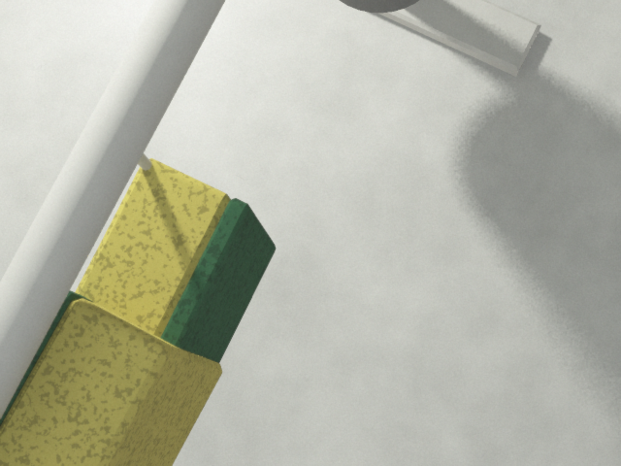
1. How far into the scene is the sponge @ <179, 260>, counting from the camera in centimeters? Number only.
31.5
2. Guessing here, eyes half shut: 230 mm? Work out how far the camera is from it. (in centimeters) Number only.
31.5
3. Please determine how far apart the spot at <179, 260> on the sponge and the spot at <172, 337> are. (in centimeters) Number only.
2.2
